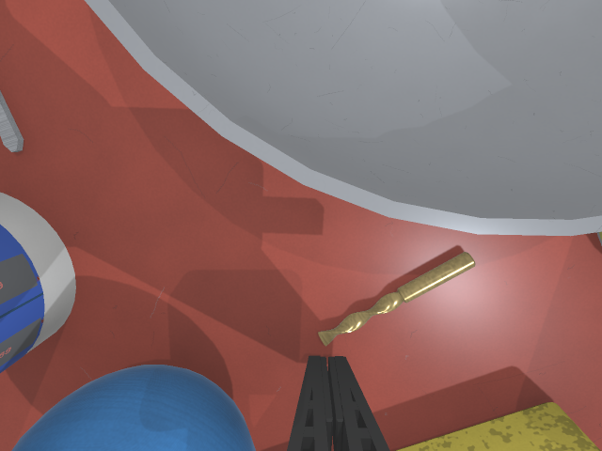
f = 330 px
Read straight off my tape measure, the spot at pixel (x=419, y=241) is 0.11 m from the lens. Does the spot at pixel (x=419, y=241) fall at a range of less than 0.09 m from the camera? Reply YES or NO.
NO.

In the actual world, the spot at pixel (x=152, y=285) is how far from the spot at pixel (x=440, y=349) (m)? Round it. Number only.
0.11

